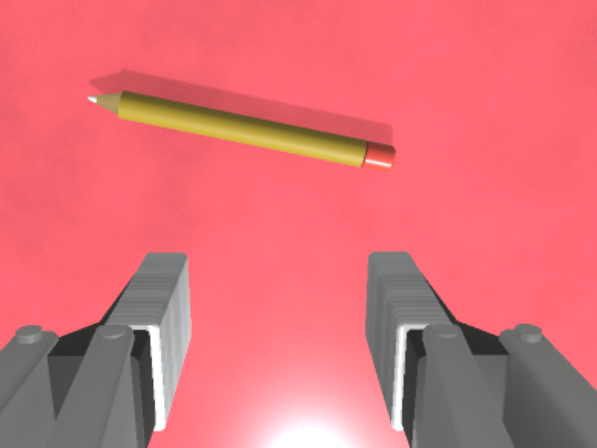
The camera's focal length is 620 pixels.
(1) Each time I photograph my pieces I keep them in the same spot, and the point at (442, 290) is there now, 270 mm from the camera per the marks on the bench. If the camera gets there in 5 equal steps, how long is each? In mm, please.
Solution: 54 mm
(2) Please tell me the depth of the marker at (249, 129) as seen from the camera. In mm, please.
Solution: 238 mm
